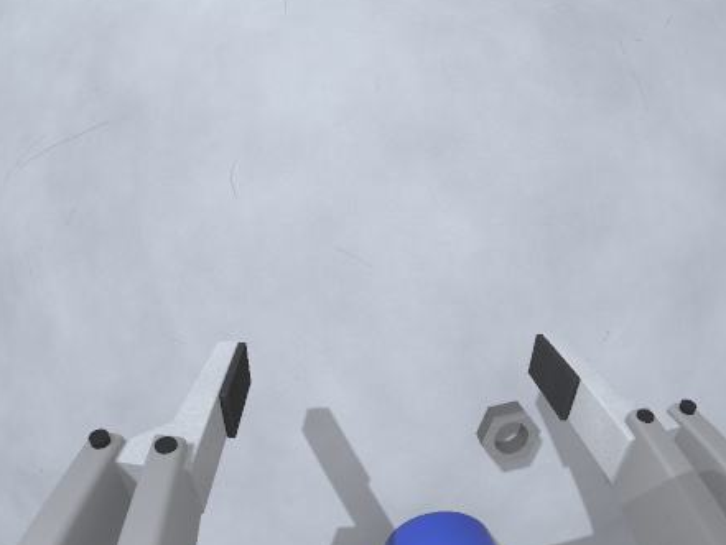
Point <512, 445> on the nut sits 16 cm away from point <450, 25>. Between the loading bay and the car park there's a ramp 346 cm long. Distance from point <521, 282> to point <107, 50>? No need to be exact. 20 cm
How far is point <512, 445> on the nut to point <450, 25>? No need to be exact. 16 cm
